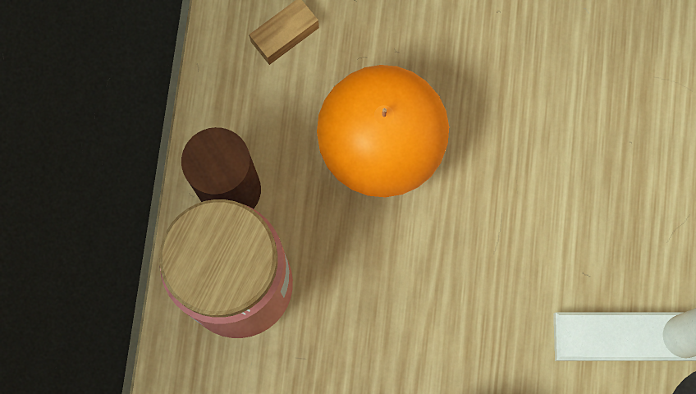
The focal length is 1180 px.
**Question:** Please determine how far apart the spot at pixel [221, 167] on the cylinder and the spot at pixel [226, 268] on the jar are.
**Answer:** Straight line: 76 mm.

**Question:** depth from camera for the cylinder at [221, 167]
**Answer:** Maybe 689 mm.

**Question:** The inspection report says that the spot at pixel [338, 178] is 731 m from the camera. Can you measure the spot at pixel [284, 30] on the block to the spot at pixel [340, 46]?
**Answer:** Around 40 mm.

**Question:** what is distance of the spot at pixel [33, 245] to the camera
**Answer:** 1087 mm from the camera.

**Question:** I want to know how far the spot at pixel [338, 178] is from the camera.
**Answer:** Roughly 731 mm. The 731 m figure must have the wrong number or unit.

